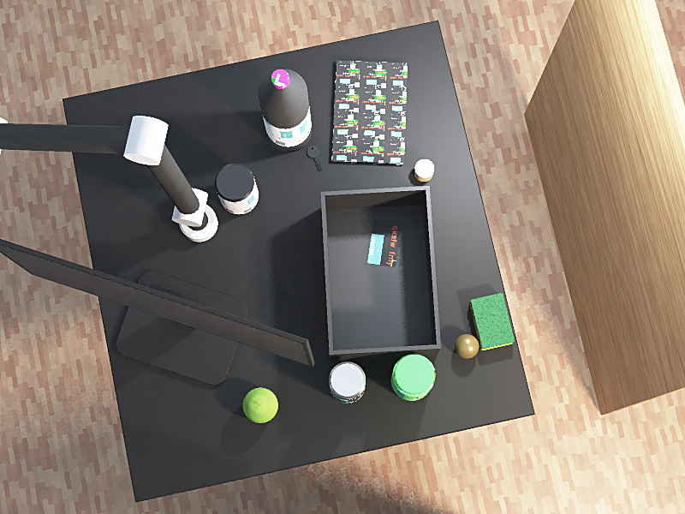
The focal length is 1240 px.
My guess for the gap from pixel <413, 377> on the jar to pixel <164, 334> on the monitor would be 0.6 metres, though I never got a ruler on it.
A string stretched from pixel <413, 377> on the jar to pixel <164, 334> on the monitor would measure 0.5 metres.
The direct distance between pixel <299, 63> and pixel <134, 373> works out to 0.7 metres.
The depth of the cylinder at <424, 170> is 2.4 metres.
